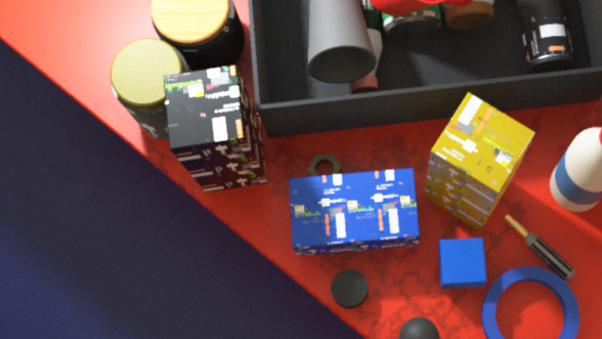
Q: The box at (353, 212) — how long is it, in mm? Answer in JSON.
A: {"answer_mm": 131}
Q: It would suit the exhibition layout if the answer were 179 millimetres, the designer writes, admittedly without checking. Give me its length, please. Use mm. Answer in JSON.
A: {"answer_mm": 131}
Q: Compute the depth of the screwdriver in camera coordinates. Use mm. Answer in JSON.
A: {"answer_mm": 1137}
